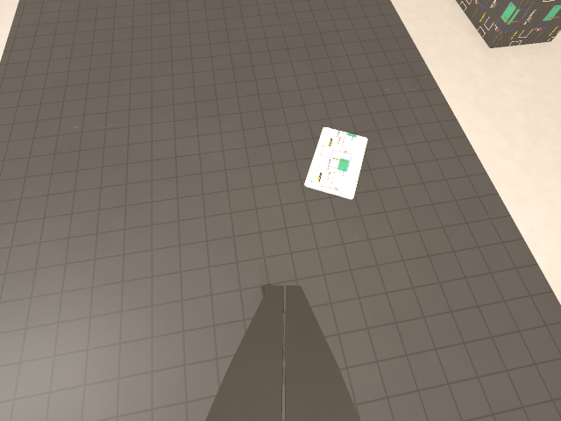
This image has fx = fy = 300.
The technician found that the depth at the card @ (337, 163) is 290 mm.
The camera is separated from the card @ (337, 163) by 290 mm.
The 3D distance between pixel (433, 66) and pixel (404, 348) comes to 1264 mm.
